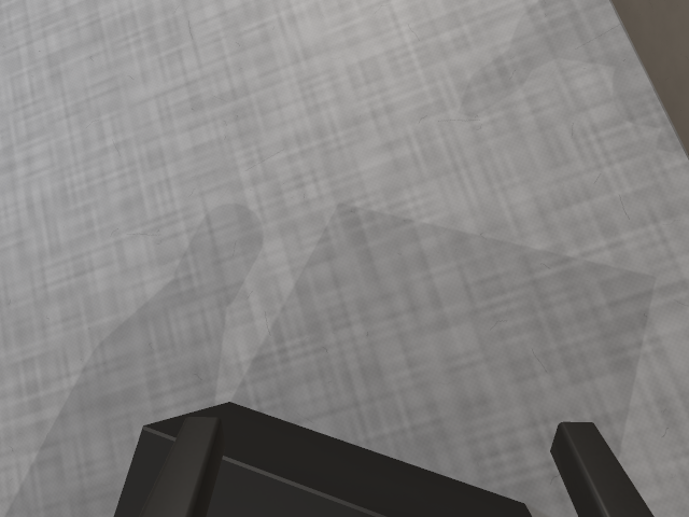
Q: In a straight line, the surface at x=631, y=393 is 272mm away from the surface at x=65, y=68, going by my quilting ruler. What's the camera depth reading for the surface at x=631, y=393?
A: Depth: 163mm.
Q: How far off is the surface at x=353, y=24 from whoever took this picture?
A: That's 206mm.
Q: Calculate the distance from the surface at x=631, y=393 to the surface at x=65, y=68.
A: It's 272mm, as stated.
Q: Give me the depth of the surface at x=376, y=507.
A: 120mm.
